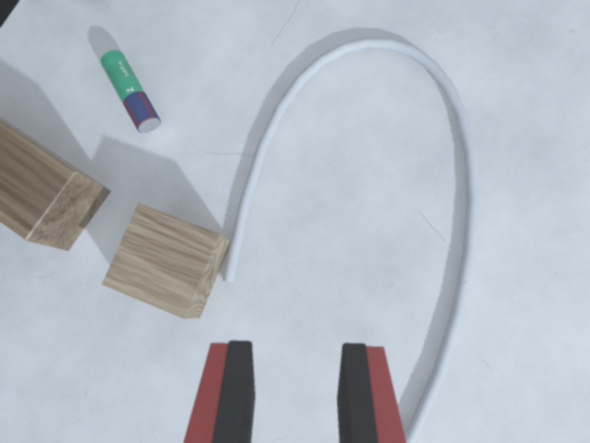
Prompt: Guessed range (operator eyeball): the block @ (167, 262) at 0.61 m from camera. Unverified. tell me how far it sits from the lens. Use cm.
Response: 23.6 centimeters

